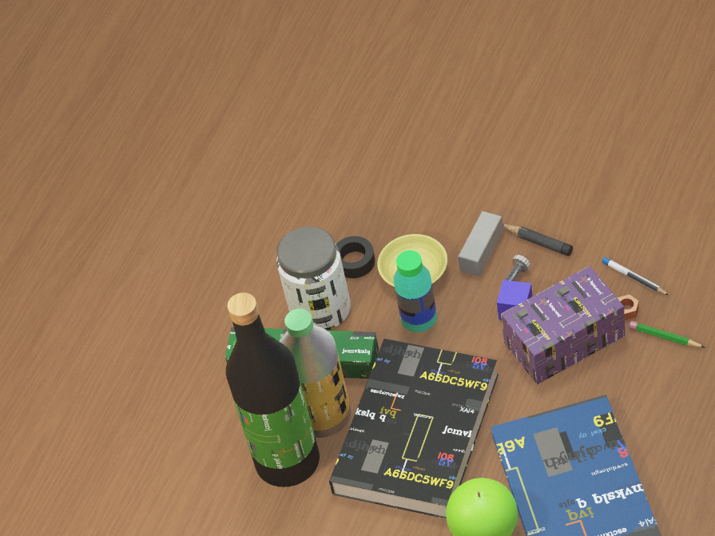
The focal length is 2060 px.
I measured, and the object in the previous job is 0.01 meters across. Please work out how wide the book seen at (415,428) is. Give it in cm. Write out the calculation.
Depth ≈ 236.7 cm
Opposite edges: (357, 407), (473, 447)
Size in the image = √((473 - 357)² + (447 - 407)²) = 123 px
True size = depth · size in the image / focal length = 236.7 · 123 / 2060 = 14.1 cm
